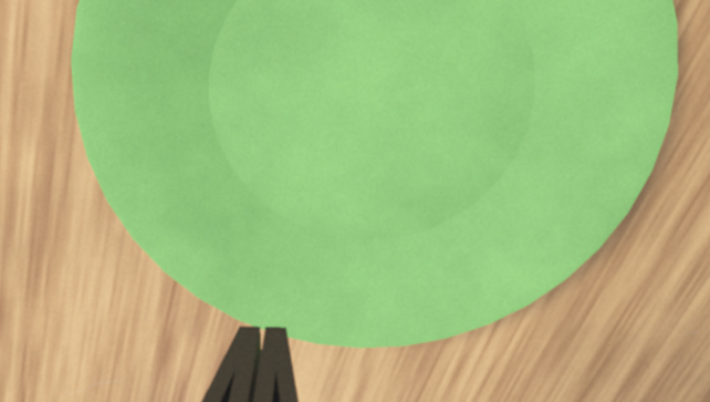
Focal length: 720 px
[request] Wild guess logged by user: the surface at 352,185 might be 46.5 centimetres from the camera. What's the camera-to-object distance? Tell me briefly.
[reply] Somewhere near 33.2 centimetres.
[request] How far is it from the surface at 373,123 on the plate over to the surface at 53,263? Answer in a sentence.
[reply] It comes to 17.6 centimetres.
